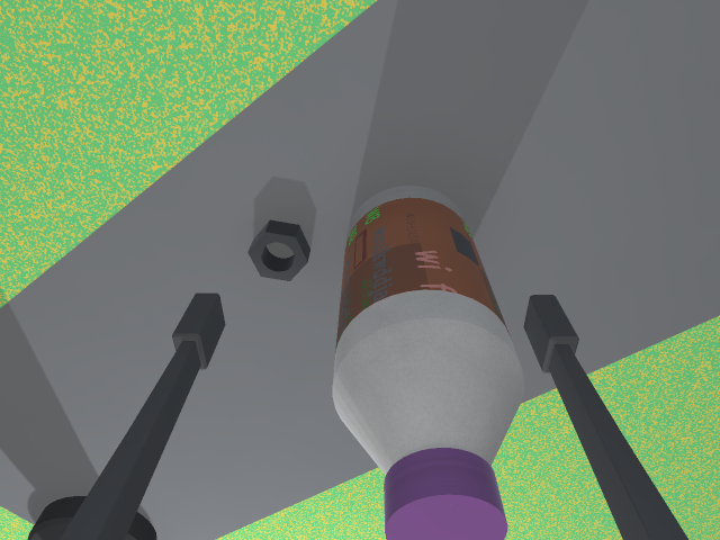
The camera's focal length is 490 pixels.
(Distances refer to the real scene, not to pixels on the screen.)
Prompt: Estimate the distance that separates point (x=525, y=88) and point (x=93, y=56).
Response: ~184 mm.

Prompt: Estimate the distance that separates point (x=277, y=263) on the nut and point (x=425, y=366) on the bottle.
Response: ~131 mm.

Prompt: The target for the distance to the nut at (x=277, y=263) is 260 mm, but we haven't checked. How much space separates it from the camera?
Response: ~249 mm.

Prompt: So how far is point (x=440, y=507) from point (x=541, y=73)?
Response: ~175 mm.

